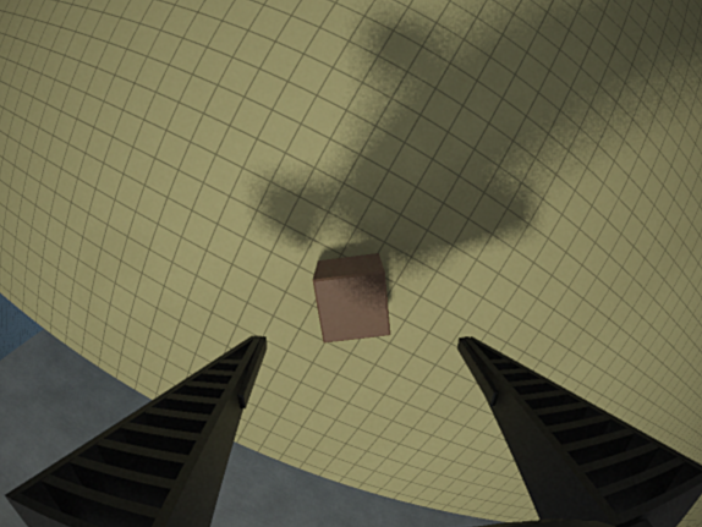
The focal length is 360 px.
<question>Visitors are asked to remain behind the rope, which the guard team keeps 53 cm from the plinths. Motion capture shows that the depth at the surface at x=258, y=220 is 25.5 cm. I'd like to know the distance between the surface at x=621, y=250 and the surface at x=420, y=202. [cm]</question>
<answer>Around 19.9 cm.</answer>
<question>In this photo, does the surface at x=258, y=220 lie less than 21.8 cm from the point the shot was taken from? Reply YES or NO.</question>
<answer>NO.</answer>
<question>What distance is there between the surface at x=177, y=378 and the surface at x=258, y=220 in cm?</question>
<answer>Around 16.9 cm.</answer>
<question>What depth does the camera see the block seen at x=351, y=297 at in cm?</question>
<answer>Around 22.5 cm.</answer>
